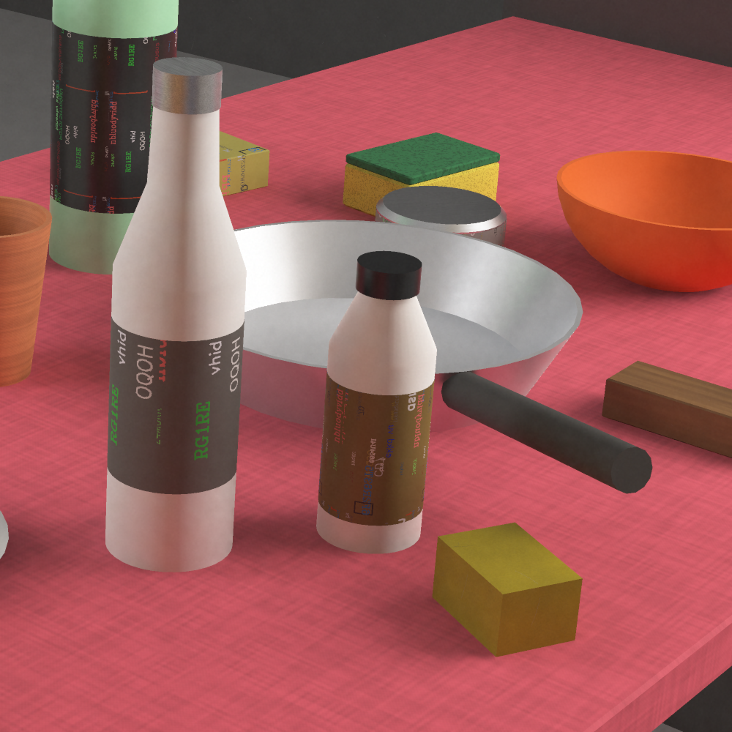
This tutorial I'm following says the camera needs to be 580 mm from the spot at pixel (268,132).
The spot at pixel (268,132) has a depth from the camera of 1650 mm.
